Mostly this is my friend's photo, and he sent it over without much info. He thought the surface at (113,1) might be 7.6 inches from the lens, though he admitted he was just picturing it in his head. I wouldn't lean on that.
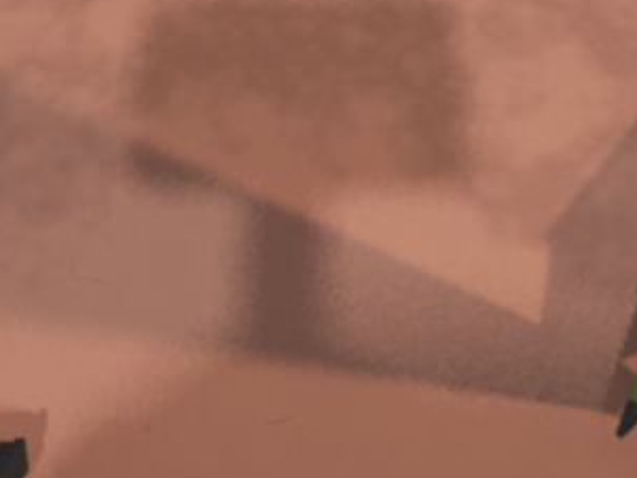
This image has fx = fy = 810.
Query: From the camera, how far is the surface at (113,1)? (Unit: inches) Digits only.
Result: 6.8
